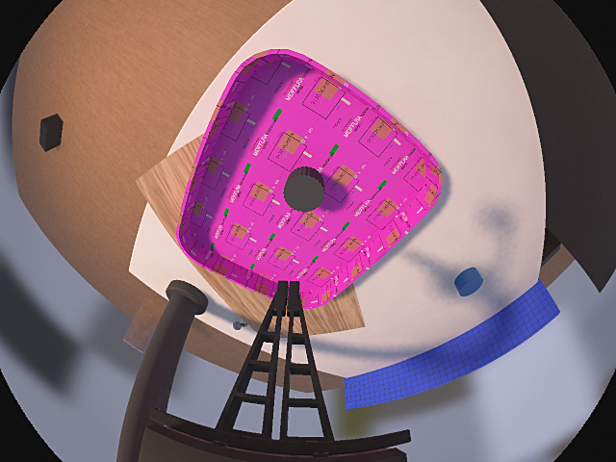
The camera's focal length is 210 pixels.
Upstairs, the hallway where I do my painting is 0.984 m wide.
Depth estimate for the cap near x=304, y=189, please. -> 0.192 m
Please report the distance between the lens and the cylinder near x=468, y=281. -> 0.274 m
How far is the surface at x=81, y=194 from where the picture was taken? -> 1.271 m
